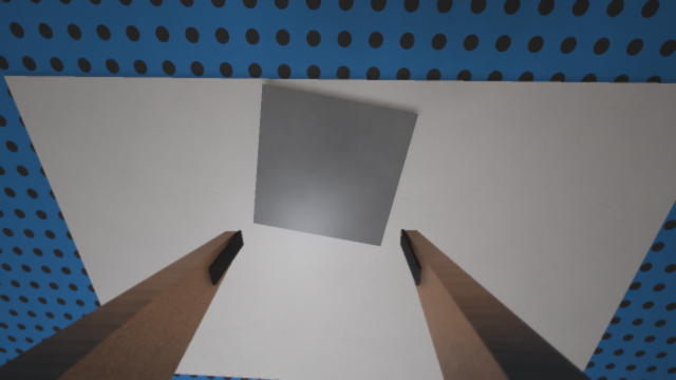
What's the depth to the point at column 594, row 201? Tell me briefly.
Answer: Around 19 centimeters.
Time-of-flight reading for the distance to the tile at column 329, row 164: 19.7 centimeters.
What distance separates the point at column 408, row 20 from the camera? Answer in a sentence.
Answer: The camera is 16.6 centimeters from the point at column 408, row 20.
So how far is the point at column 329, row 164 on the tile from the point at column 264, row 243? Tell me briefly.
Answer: Straight line: 10 centimeters.
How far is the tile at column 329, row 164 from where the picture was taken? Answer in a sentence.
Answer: The camera is 19.7 centimeters from the tile at column 329, row 164.
